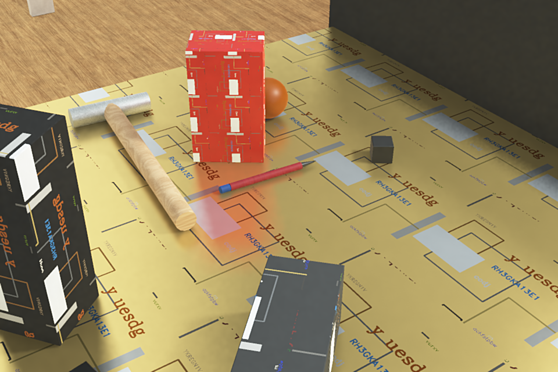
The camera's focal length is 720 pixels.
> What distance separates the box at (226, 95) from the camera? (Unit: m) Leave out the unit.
0.86
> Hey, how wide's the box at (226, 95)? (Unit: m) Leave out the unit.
0.091
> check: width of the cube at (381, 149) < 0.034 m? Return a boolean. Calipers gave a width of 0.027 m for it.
True
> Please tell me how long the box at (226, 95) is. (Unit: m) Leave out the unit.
0.151
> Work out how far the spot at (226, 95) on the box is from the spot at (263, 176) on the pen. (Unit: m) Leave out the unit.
0.1
